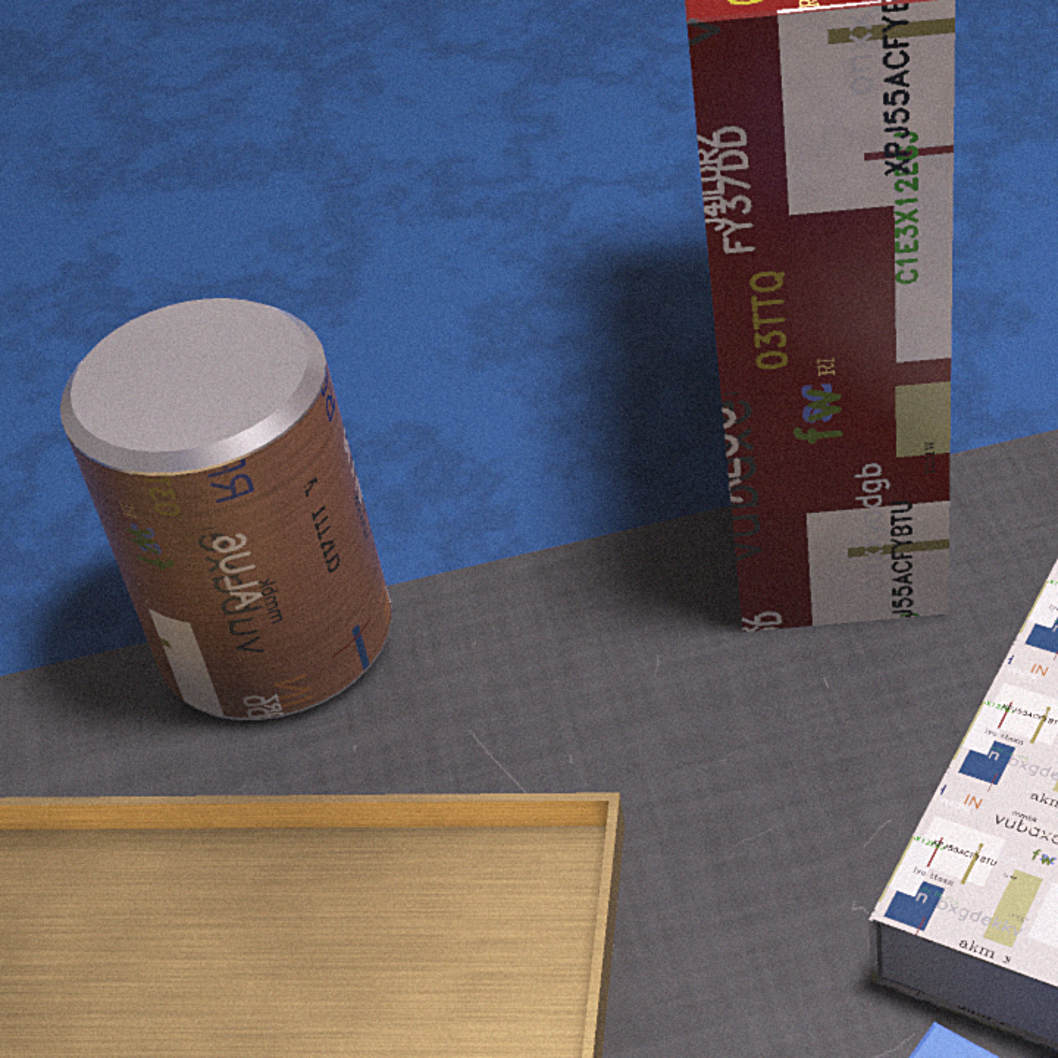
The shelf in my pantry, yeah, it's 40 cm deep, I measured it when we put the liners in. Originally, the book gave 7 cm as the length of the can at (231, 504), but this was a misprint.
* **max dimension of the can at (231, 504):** 13 cm
